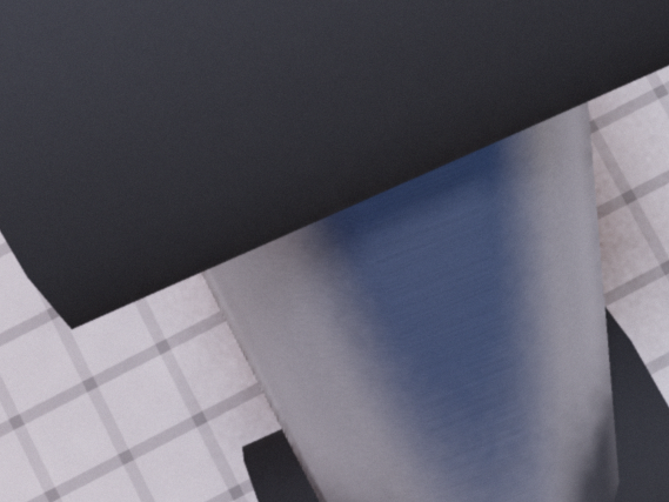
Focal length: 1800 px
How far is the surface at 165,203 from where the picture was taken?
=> 192 mm
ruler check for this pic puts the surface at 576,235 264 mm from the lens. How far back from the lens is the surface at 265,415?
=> 552 mm
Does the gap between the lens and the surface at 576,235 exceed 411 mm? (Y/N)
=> N
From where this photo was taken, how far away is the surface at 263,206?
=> 191 mm
